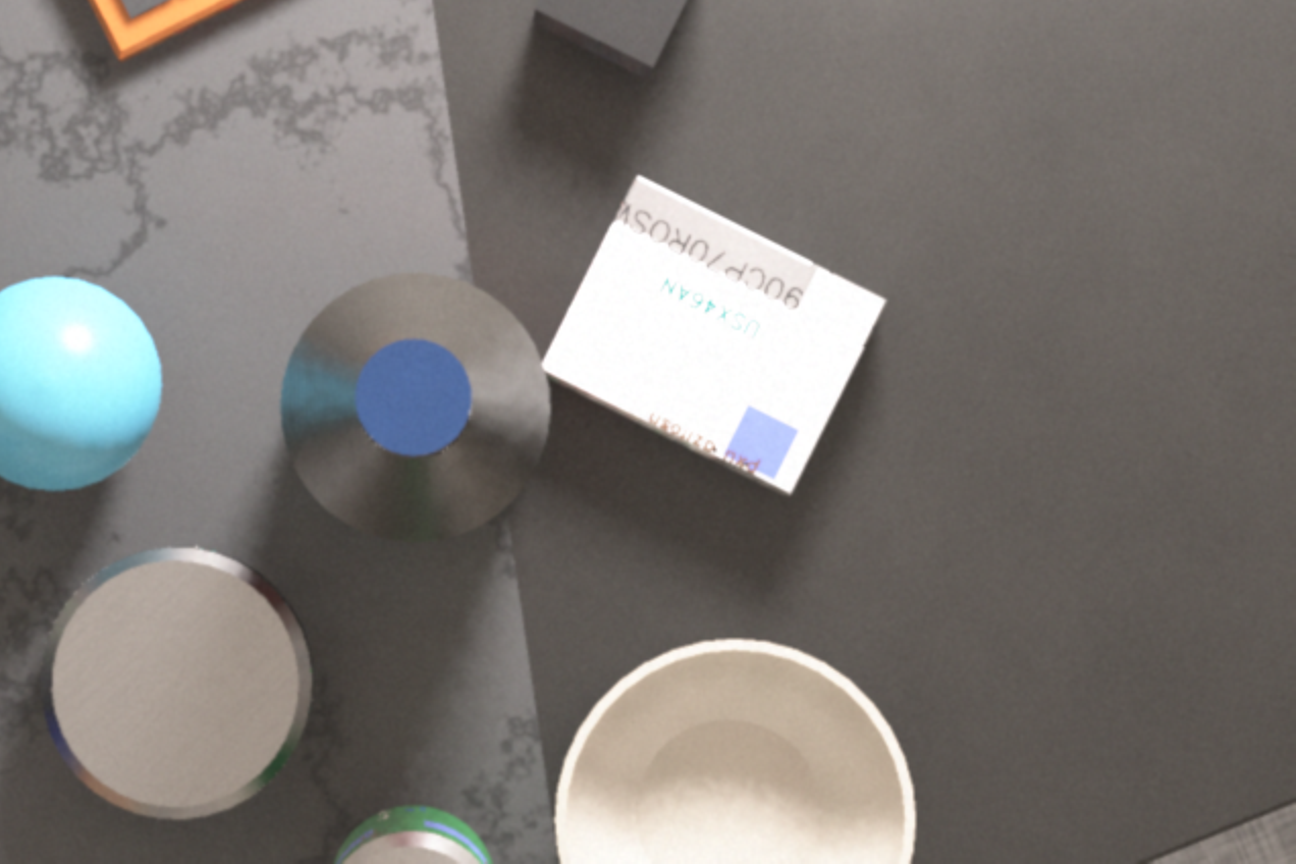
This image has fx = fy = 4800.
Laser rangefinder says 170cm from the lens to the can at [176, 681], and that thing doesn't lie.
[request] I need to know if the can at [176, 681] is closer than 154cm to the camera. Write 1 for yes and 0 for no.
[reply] 0
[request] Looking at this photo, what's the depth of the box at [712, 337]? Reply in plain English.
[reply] The scene depth at the box at [712, 337] is 171cm.
